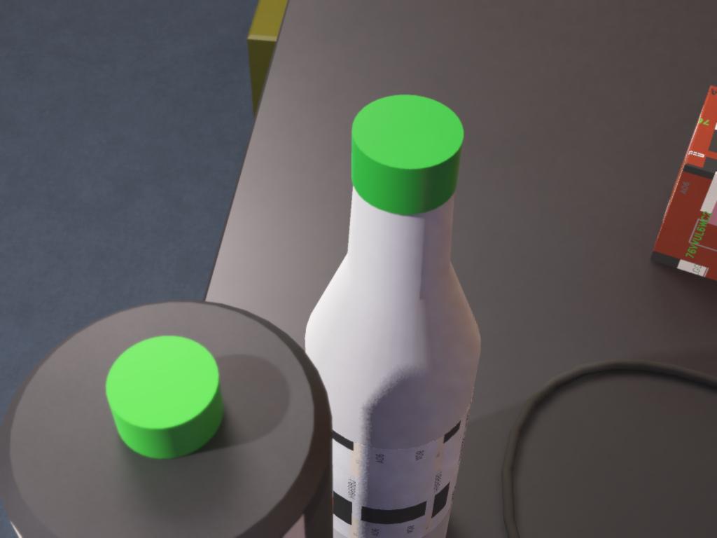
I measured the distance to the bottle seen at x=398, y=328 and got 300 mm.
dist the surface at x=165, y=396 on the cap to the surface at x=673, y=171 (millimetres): 464
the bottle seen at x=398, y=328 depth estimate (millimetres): 300
